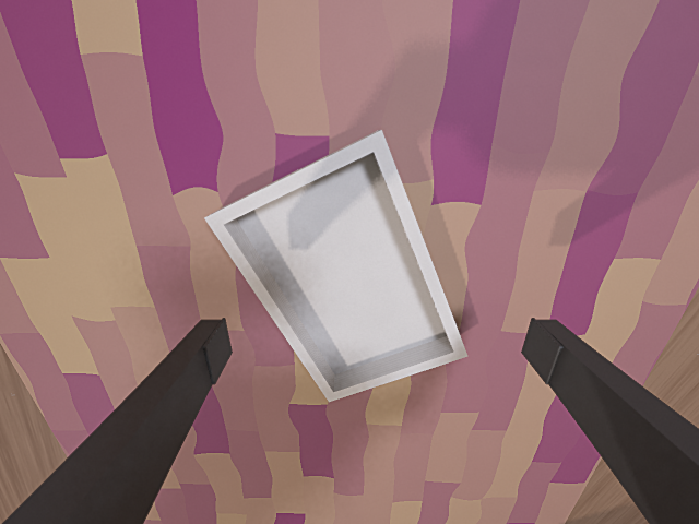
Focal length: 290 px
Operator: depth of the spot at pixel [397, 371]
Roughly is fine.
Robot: 15 centimetres
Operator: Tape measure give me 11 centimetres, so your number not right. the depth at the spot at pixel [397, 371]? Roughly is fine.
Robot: 11 centimetres
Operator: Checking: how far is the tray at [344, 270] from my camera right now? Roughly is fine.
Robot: 10 centimetres
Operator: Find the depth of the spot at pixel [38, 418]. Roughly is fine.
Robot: 14 centimetres
